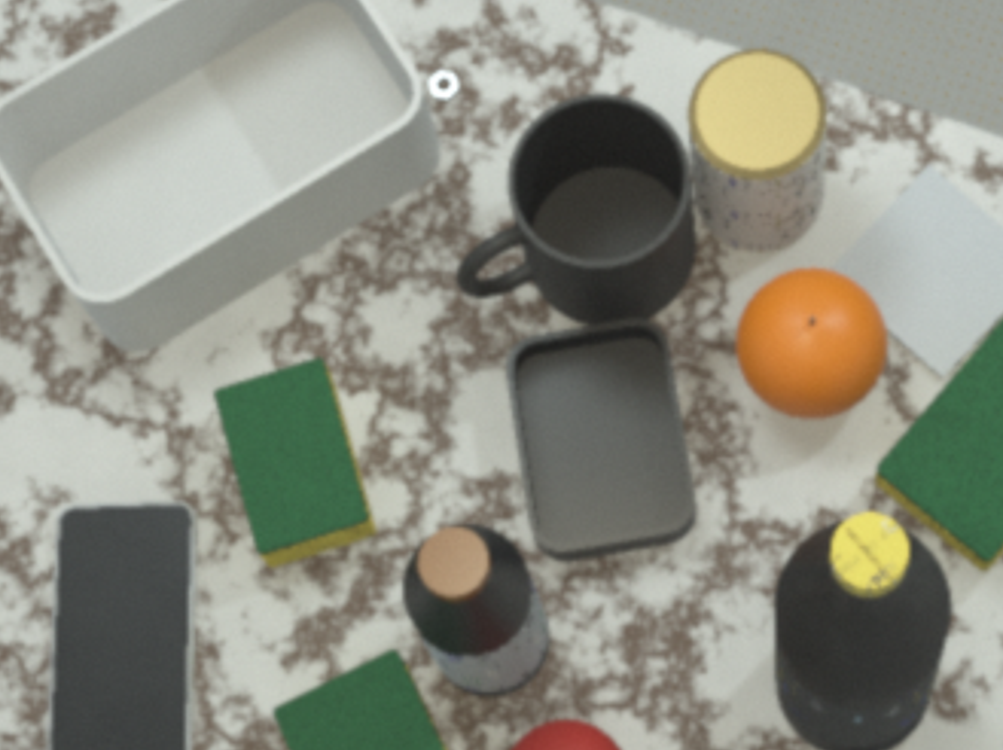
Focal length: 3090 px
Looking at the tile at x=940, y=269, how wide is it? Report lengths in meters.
0.08 m
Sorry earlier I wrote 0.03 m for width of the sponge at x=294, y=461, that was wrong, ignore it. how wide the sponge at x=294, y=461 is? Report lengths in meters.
0.06 m
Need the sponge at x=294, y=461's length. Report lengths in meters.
0.09 m
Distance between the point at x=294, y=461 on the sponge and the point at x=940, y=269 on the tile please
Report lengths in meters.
0.33 m
